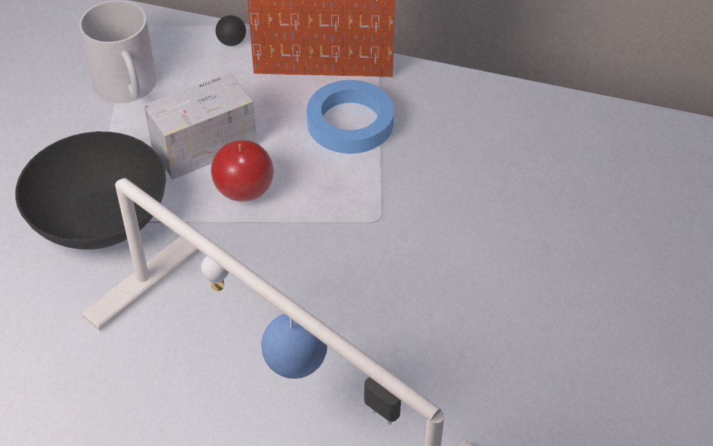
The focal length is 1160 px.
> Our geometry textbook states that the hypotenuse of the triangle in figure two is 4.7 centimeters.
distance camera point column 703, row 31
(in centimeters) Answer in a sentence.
The depth of point column 703, row 31 is 177.5 centimeters.
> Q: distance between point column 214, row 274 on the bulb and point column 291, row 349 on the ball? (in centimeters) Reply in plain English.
Straight-line distance, point column 214, row 274 on the bulb to point column 291, row 349 on the ball: 11.4 centimeters.
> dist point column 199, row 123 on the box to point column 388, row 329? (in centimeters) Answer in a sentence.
The segment joining point column 199, row 123 on the box and point column 388, row 329 has a length of 34.9 centimeters.
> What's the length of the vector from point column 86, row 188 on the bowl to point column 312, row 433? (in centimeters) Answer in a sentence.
Between point column 86, row 188 on the bowl and point column 312, row 433, the distance is 45 centimeters.
